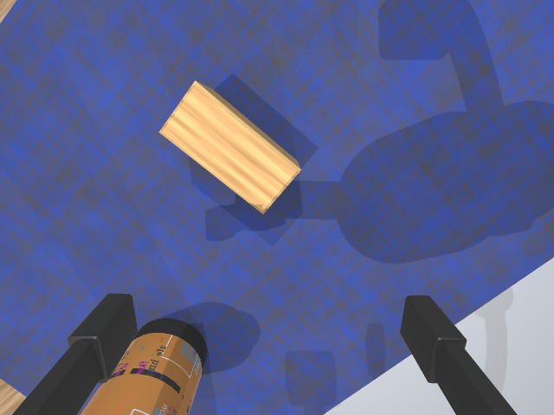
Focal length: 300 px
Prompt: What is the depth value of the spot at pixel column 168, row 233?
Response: ~0.189 m

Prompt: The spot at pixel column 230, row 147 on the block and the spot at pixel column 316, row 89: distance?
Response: ~0.063 m

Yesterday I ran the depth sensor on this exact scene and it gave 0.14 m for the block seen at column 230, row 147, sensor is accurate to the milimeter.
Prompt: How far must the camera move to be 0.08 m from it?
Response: 0.06 m

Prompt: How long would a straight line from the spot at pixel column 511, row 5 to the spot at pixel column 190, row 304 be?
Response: ~0.255 m

